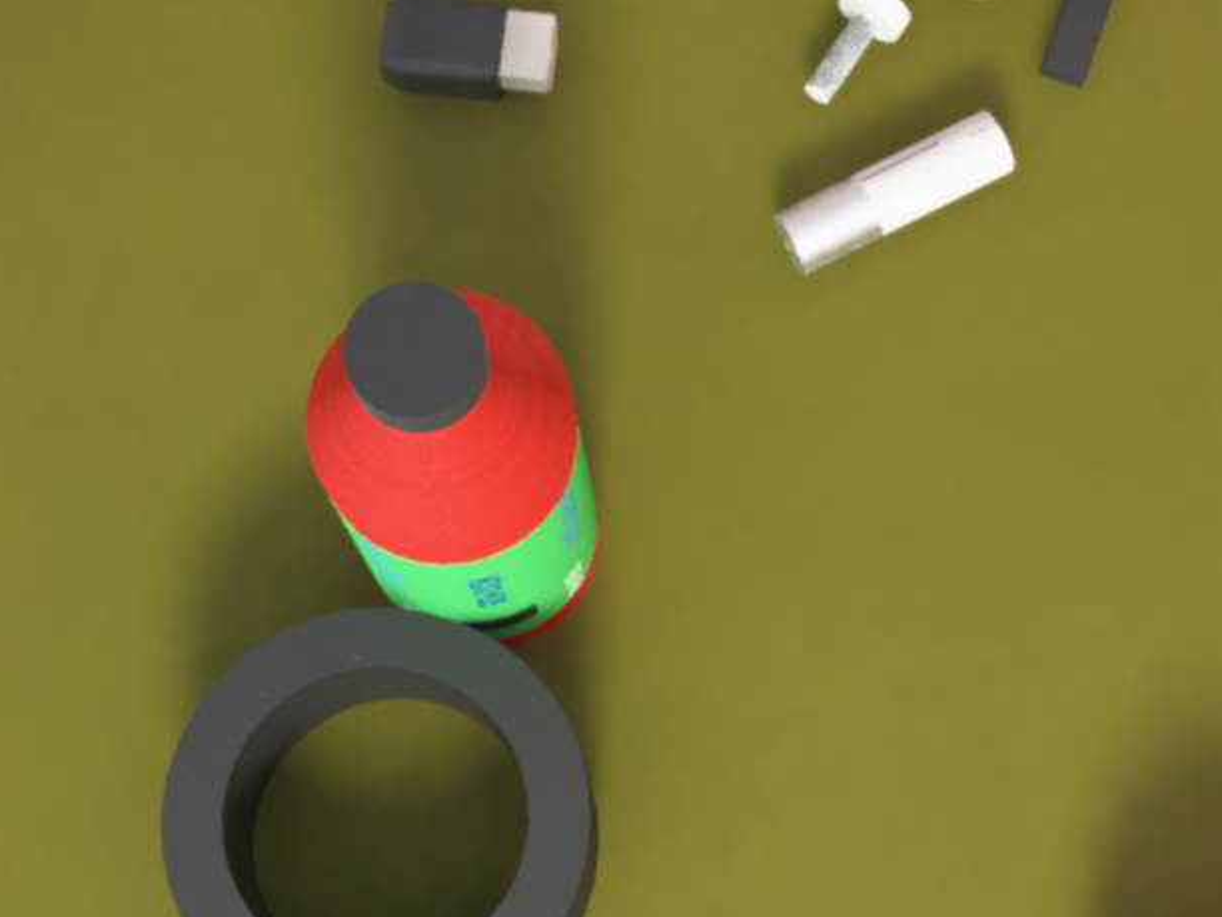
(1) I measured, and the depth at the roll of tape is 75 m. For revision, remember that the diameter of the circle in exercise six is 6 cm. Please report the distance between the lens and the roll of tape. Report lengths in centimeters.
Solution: About 74.6 cm, going by the photo. Is 75 m a typo?
